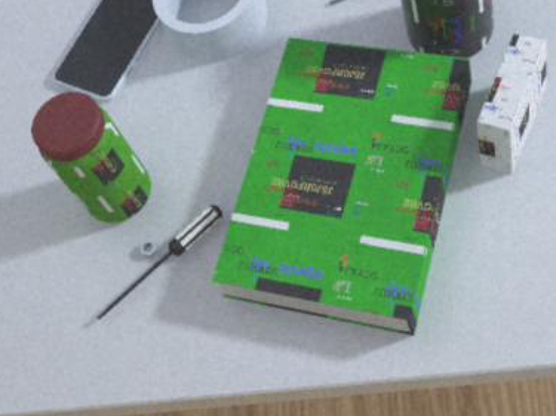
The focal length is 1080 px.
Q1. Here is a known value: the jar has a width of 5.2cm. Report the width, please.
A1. 5.2cm

